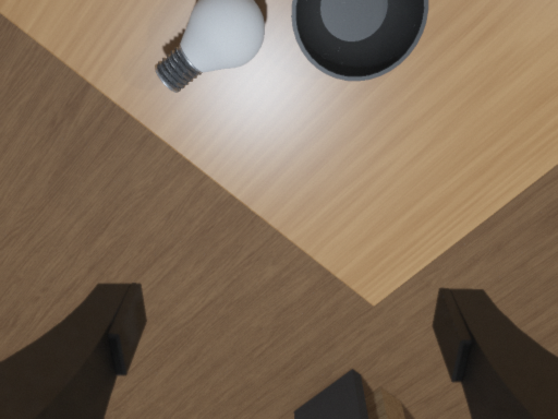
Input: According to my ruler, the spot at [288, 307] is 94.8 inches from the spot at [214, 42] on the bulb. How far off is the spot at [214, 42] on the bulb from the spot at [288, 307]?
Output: It's 94.8 inches, as stated.
